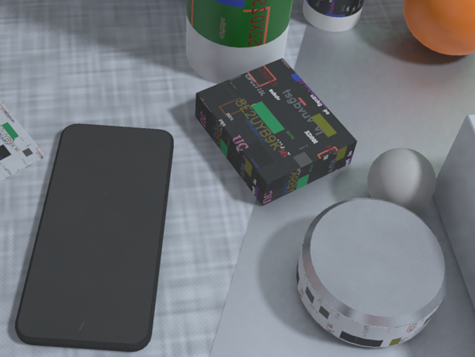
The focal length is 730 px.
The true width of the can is 82 mm.
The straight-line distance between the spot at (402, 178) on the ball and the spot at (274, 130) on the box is 89 mm.
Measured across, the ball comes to 41 mm.
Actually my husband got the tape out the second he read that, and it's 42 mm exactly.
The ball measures 42 mm across.
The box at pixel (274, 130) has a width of 78 mm.
